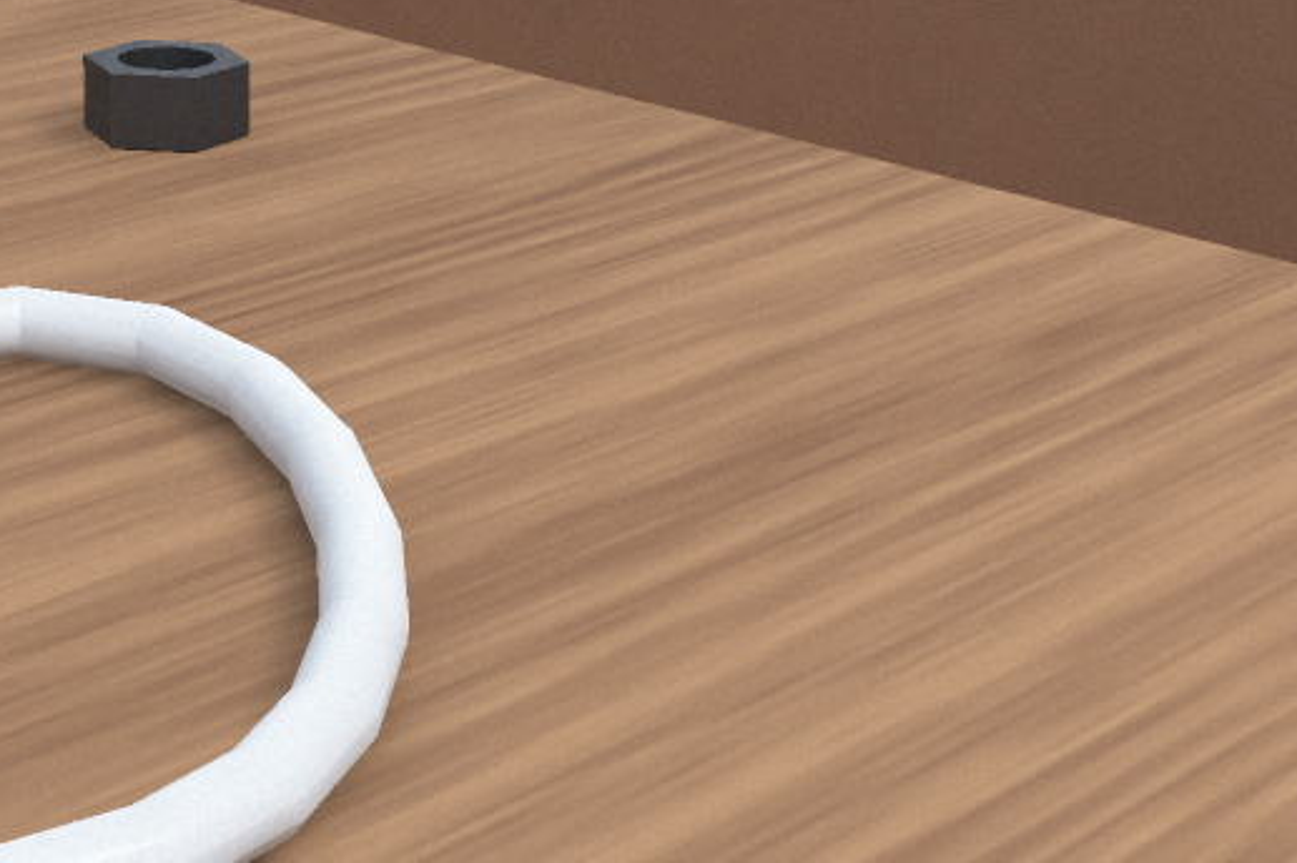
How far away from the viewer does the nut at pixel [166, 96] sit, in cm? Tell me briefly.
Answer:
It's 32.3cm away.
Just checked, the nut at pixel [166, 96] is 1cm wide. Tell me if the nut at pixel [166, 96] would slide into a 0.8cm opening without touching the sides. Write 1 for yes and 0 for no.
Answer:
0
